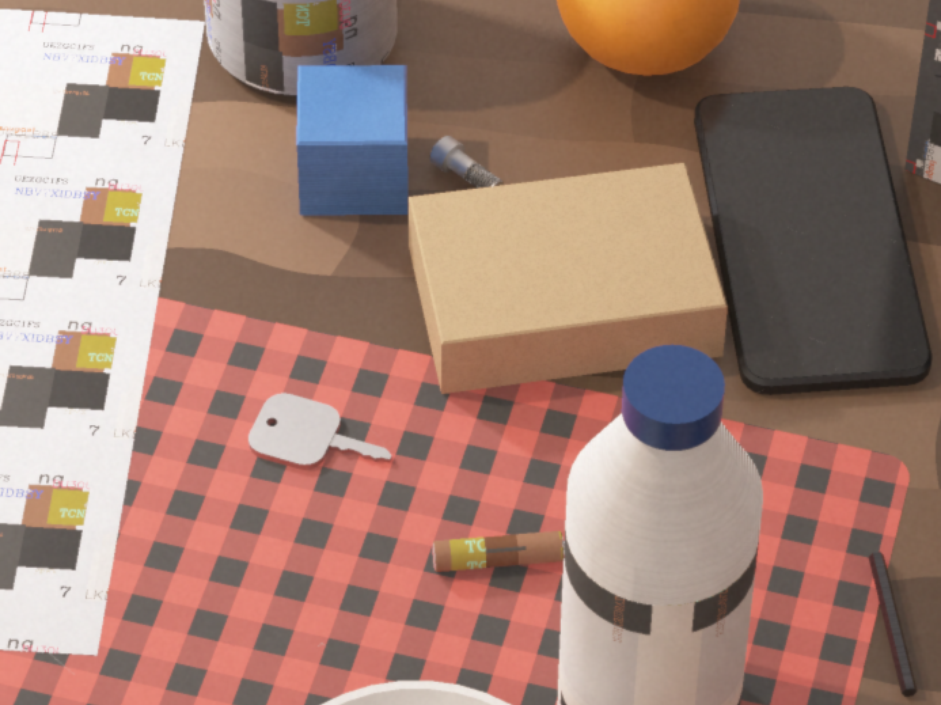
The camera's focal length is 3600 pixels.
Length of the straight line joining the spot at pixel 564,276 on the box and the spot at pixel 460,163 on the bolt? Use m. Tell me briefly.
roughly 0.08 meters

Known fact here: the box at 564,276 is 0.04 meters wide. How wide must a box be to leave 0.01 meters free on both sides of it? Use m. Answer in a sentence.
It works out to 0.06 meters.

